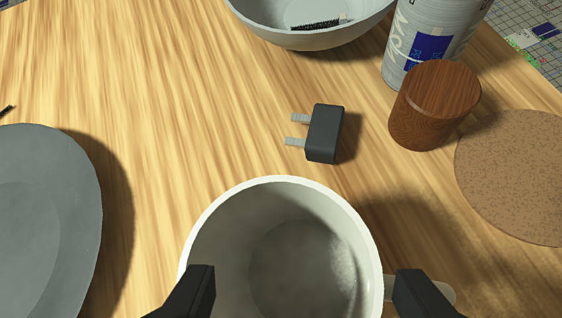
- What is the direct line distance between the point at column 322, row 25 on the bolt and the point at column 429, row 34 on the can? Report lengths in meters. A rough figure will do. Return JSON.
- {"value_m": 0.11}
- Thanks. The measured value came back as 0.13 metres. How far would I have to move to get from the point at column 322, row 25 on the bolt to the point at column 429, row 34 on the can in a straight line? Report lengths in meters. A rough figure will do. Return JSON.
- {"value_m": 0.13}
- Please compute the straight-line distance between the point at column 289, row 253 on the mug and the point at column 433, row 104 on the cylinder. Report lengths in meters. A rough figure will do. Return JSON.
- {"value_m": 0.15}
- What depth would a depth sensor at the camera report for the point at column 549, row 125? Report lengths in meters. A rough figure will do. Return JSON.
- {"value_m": 0.23}
